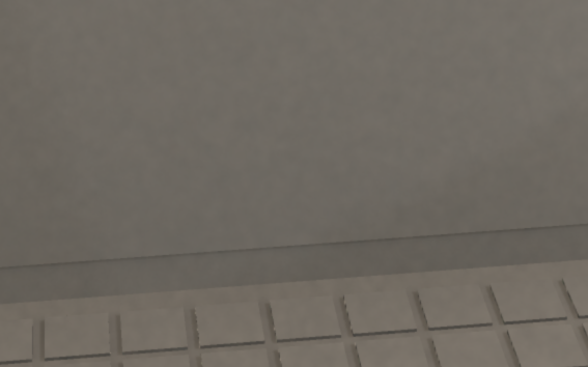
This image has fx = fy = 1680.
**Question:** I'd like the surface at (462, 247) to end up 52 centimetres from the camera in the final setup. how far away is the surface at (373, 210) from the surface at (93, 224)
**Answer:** ~7.2 centimetres.

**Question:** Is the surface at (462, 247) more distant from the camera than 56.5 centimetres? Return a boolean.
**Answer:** False

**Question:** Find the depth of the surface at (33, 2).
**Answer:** ~42.1 centimetres.

